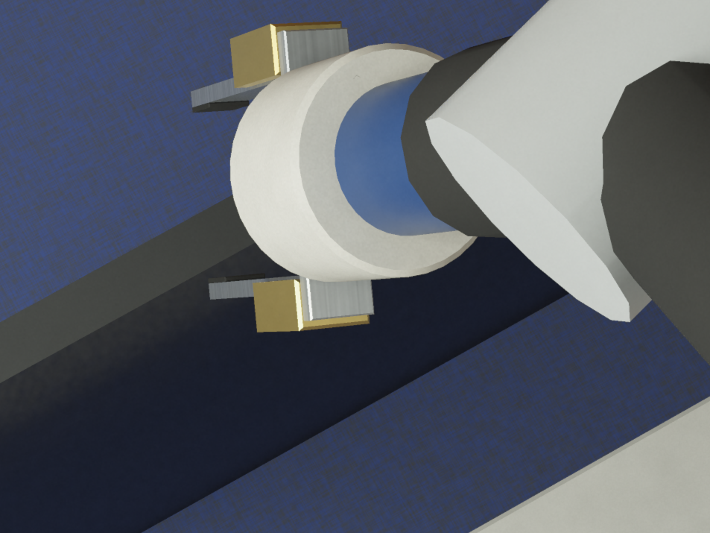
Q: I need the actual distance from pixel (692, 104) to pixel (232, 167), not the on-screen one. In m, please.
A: 0.209 m
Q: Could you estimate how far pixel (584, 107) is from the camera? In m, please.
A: 0.459 m
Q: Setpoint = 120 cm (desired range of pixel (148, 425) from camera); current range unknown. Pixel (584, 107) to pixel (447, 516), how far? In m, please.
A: 1.345 m
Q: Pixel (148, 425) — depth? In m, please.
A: 1.146 m
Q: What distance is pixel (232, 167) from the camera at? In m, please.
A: 0.629 m
